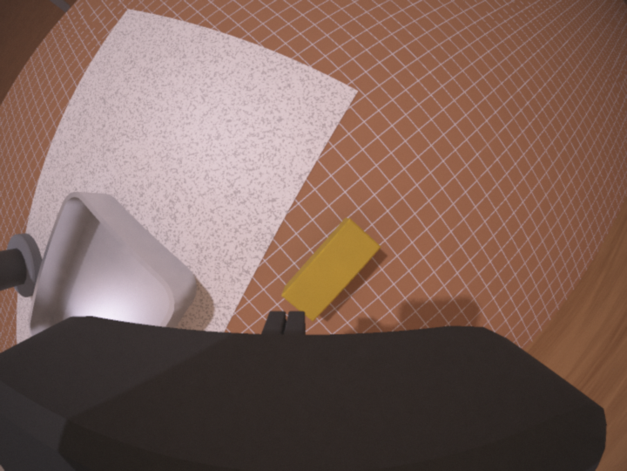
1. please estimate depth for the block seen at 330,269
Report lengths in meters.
~0.222m
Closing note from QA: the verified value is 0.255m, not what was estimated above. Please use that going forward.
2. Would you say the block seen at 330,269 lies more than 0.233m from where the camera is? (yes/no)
yes
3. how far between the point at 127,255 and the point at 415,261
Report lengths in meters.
~0.337m
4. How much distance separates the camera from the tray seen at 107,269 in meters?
~0.29m
